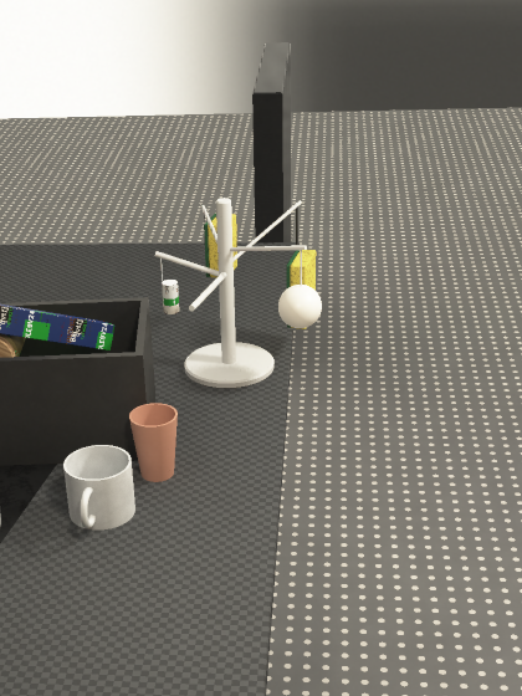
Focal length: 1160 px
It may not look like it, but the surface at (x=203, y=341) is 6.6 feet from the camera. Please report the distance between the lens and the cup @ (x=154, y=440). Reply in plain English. The z-distance from the camera to the cup @ (x=154, y=440) is 5.1 feet.
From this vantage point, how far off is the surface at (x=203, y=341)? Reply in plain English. Seen from the camera, the surface at (x=203, y=341) lies at a depth of 6.6 feet.
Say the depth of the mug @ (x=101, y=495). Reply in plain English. The mug @ (x=101, y=495) is at a depth of 4.9 feet.
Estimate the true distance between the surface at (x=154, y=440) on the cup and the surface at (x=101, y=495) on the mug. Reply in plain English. The 3D distance between the surface at (x=154, y=440) on the cup and the surface at (x=101, y=495) on the mug comes to 0.4 feet.
